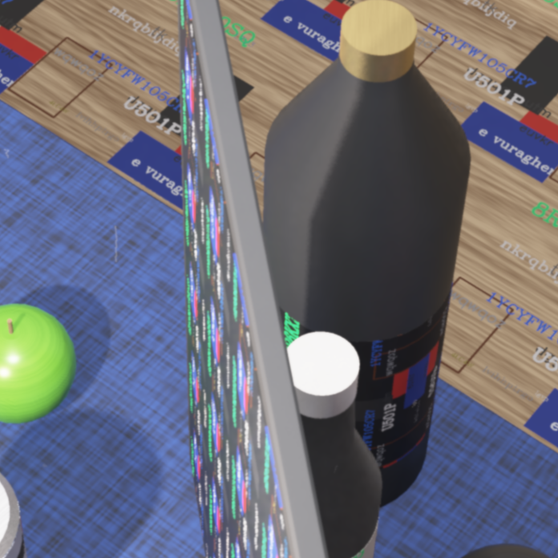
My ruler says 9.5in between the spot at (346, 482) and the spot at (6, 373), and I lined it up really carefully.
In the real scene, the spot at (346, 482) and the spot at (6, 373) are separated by 9.5in, point to point.
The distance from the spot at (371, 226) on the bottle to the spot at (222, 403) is 8.2in.
